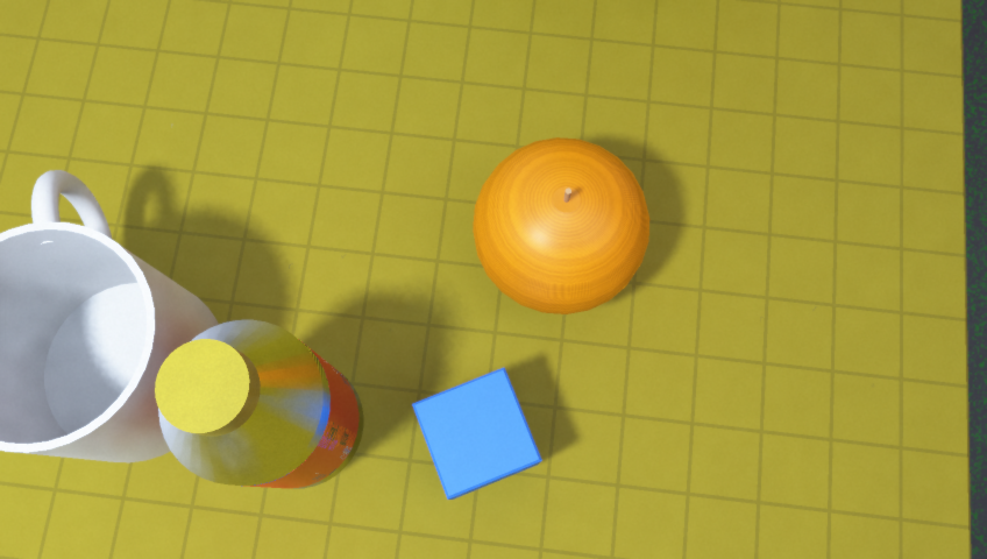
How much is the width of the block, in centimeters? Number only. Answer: 4.2
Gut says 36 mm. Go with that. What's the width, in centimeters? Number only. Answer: 4.2
